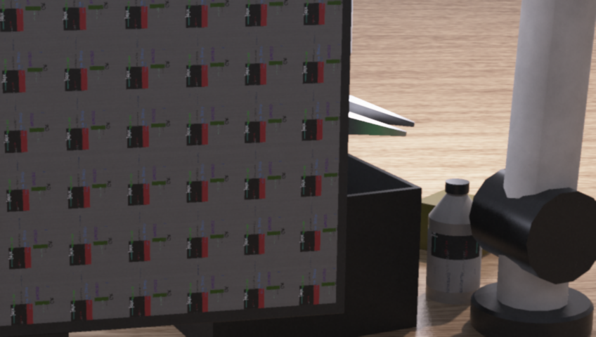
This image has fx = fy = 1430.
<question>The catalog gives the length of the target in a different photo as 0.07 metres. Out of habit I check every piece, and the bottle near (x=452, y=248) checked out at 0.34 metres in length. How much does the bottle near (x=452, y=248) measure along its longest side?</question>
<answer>0.34 metres.</answer>
